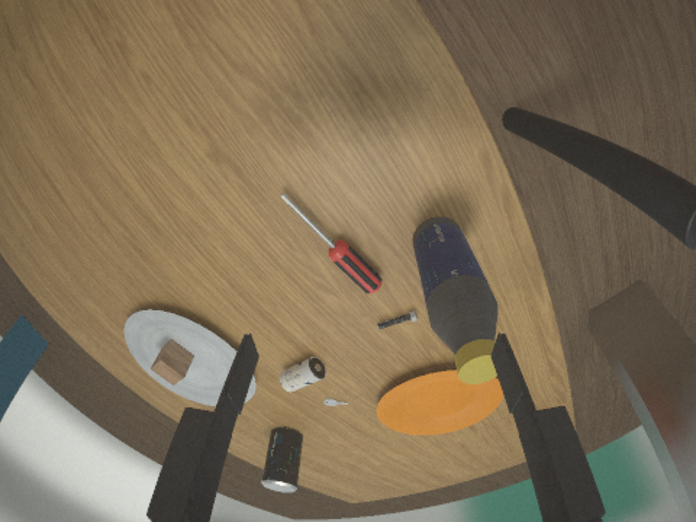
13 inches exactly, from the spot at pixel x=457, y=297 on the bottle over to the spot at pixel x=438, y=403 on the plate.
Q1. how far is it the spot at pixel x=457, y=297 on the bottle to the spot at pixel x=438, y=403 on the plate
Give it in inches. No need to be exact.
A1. 13 inches

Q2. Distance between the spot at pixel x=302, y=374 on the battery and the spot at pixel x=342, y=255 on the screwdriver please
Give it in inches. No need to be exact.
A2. 7 inches

